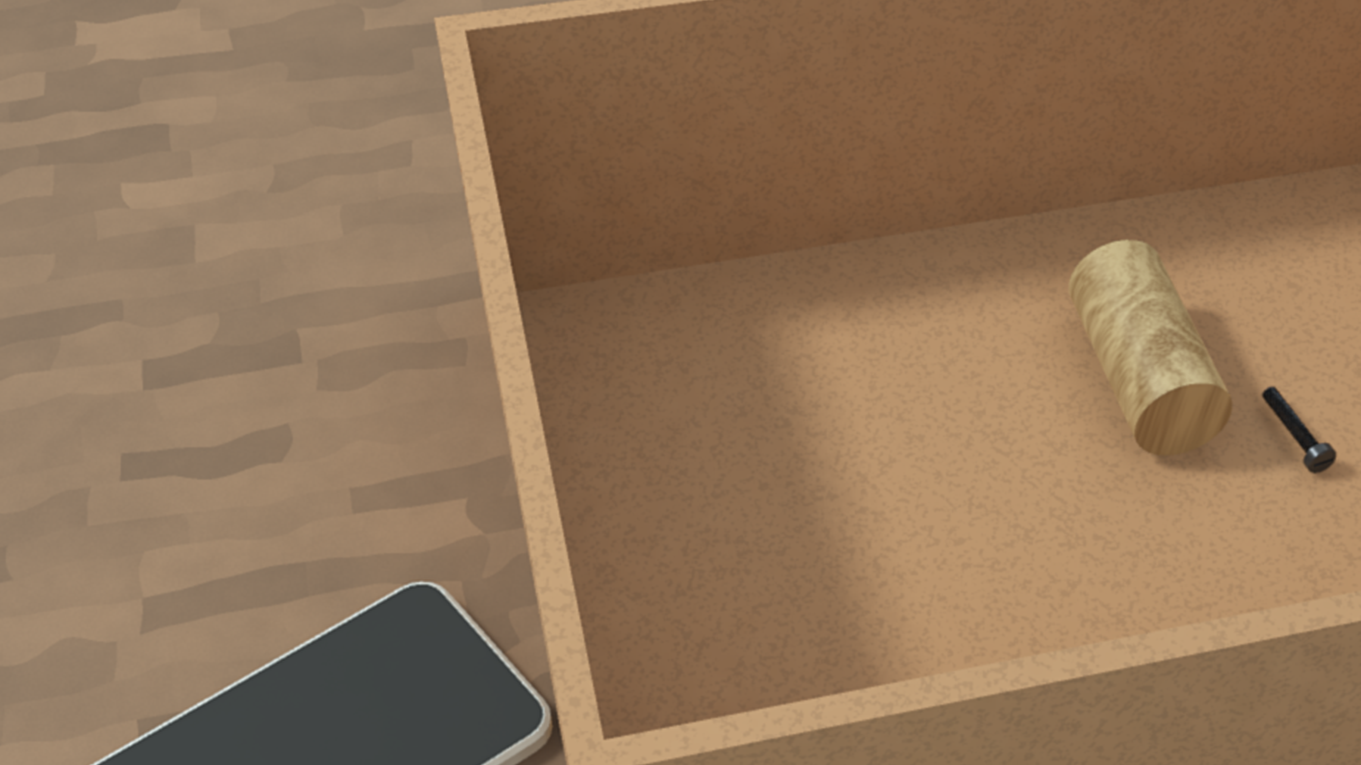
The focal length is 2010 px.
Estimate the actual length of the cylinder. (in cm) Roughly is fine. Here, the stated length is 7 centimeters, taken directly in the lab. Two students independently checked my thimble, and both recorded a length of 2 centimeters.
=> 7 centimeters
